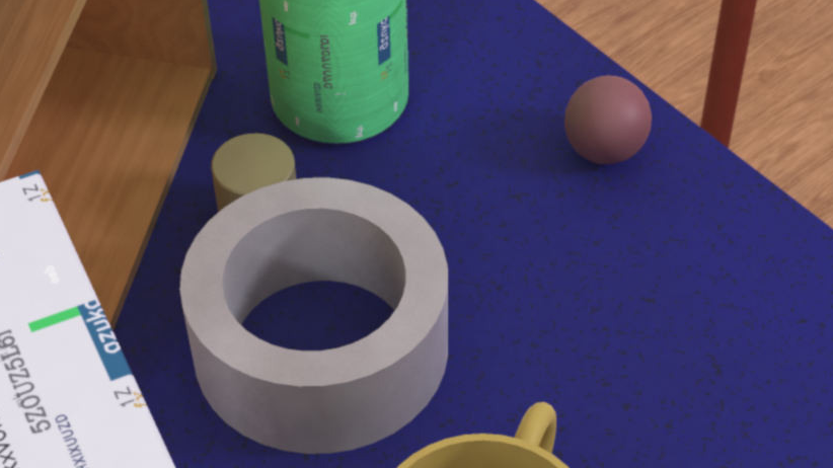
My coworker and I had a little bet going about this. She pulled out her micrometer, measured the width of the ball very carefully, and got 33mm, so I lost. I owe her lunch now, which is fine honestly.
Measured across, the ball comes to 33mm.
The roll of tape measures 91mm across.
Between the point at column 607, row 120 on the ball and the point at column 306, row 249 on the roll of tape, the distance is 126mm.
